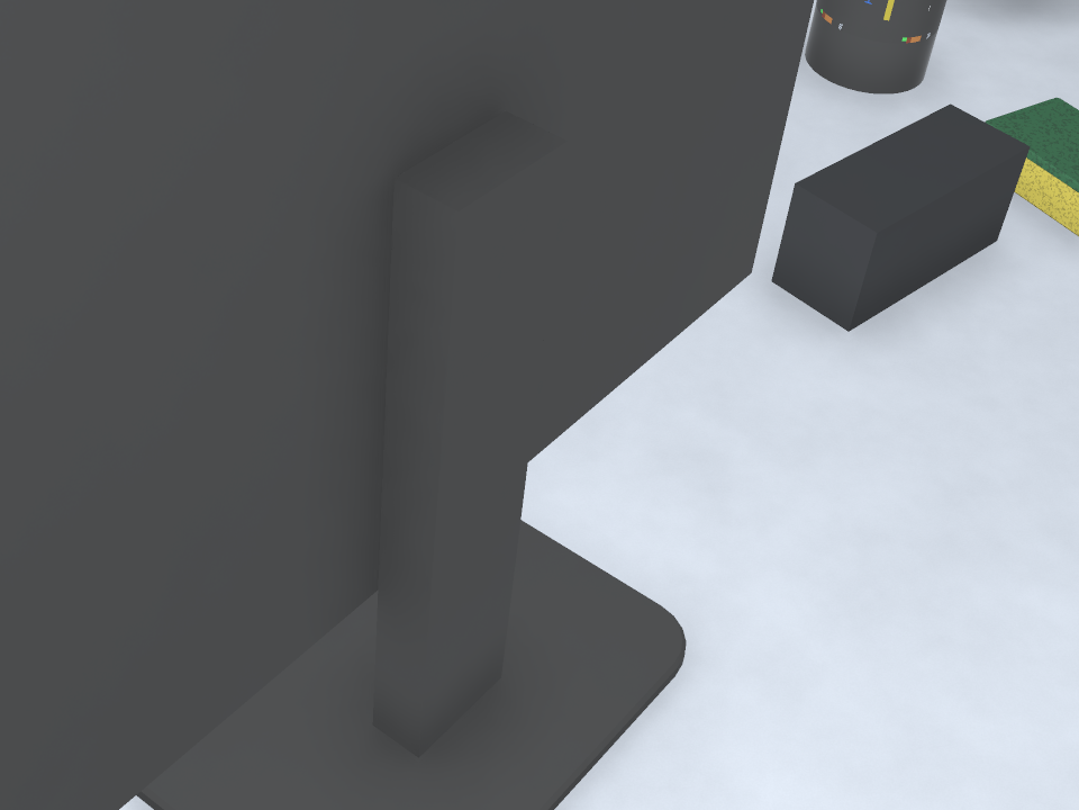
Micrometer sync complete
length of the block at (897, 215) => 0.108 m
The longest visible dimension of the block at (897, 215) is 0.108 m.
